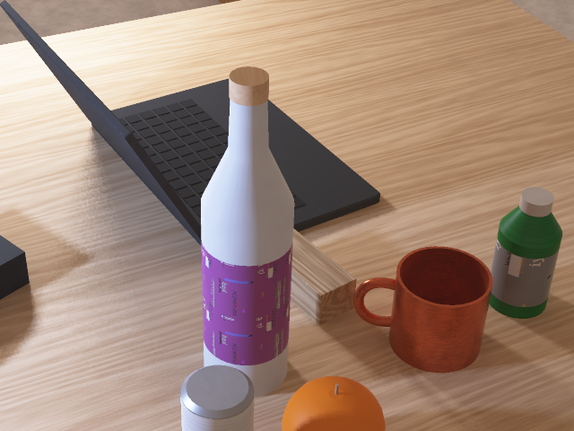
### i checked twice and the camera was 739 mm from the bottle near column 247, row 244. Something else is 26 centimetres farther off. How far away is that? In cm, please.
That would be 99.9 centimetres.

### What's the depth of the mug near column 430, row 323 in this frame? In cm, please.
Depth: 83 centimetres.

